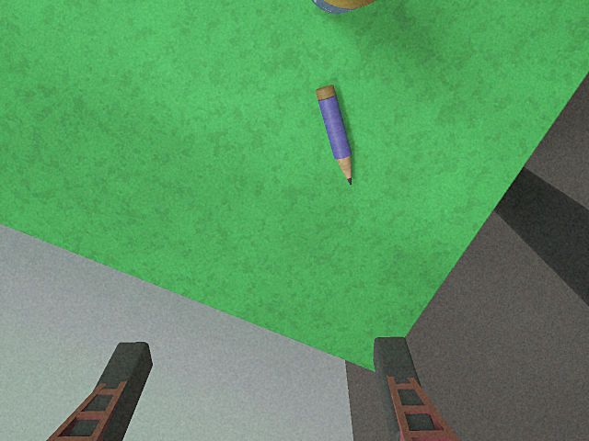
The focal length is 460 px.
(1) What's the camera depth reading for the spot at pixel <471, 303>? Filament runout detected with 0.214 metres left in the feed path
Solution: 1.523 metres
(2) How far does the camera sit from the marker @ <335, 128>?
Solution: 0.387 metres
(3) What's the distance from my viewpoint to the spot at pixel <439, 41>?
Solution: 0.373 metres
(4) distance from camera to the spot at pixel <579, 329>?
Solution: 1.55 metres
